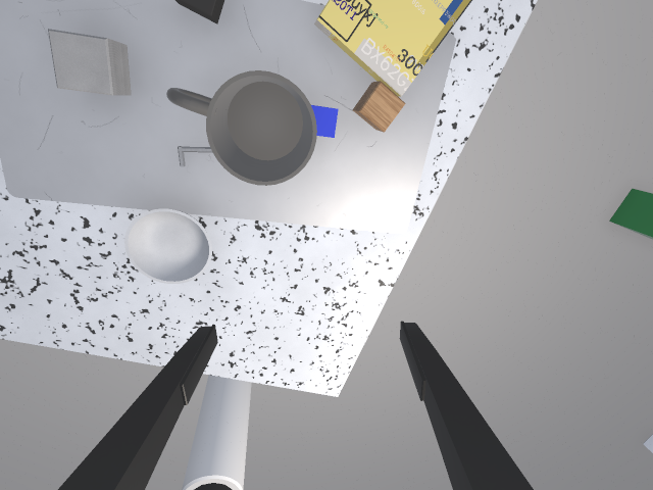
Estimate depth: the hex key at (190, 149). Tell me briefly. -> Somewhere near 0.324 meters.
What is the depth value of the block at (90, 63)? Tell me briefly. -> About 0.257 meters from the camera.
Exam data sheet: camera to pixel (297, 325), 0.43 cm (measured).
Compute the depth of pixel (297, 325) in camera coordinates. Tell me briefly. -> 0.43 cm can't be right. It looks like about 0.43 meters.
